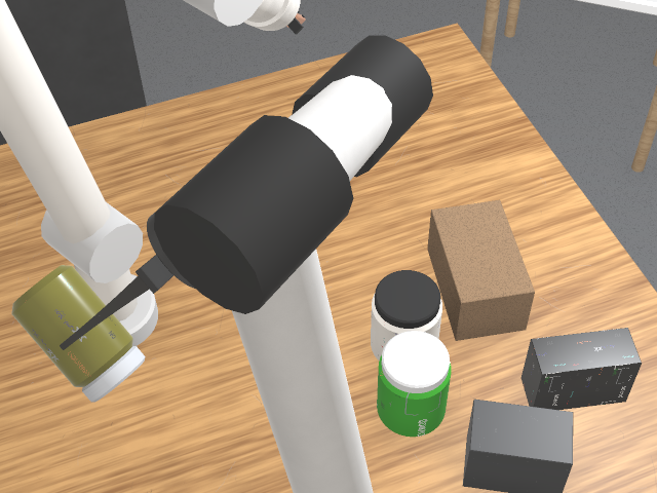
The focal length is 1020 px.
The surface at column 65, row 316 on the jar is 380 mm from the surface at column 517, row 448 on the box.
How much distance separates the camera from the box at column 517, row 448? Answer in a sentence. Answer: The range from the camera to the box at column 517, row 448 is 791 mm.
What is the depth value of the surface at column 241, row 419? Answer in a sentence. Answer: The depth of the surface at column 241, row 419 is 883 mm.
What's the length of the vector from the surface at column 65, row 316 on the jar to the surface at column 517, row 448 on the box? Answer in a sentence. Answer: As the crow flies, the surface at column 65, row 316 on the jar to the surface at column 517, row 448 on the box is 380 mm.
